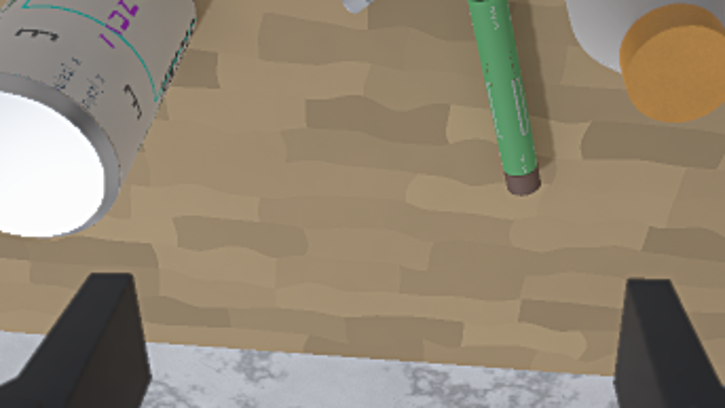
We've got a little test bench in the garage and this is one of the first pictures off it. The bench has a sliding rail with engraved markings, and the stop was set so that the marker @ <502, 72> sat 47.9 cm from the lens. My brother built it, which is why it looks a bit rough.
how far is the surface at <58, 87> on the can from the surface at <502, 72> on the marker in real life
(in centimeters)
roughly 22.3 cm
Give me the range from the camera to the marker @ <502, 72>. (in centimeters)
47.9 cm
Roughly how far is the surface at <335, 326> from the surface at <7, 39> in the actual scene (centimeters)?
roughly 32 cm
